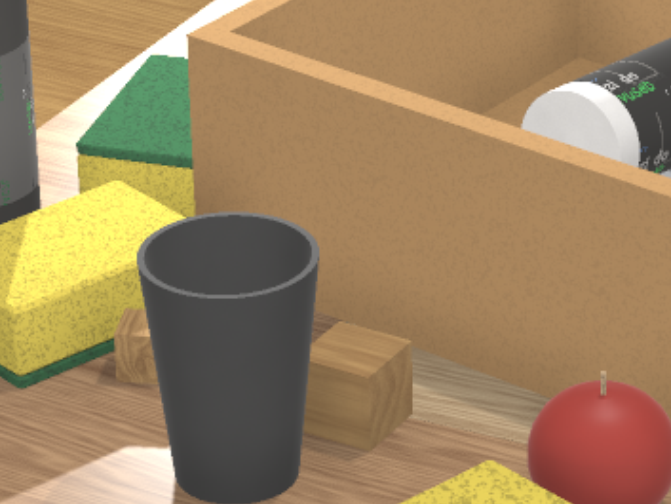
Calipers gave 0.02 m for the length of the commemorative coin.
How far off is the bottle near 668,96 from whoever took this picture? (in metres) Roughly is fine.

1.8

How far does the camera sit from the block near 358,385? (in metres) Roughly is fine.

1.7

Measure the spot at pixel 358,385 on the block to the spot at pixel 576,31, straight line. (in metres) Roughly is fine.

0.4

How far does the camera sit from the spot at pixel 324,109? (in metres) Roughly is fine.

1.7

